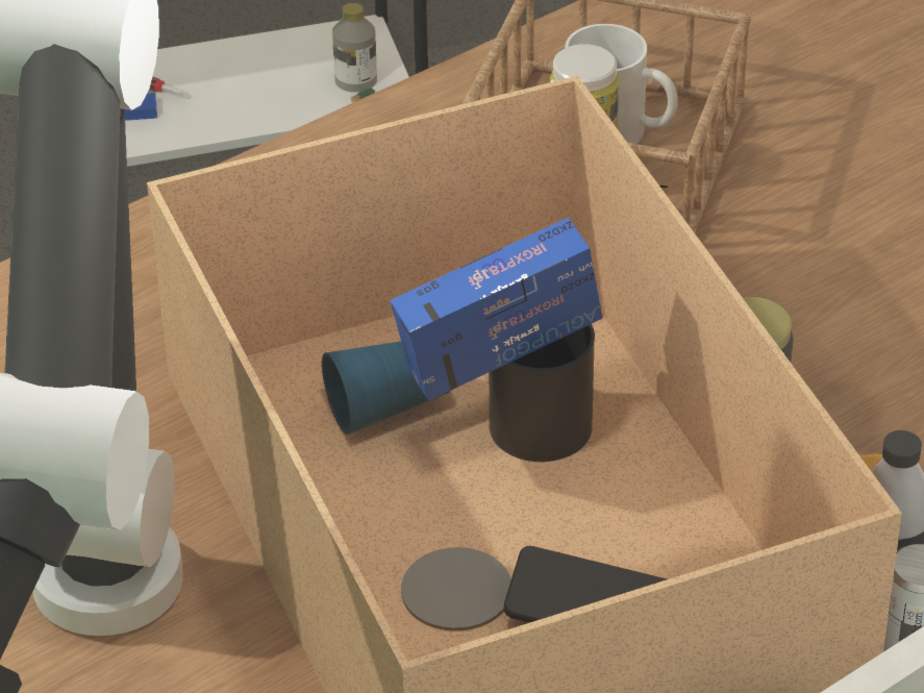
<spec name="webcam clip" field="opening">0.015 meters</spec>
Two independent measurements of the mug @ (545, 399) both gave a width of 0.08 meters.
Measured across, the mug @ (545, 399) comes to 0.08 meters.
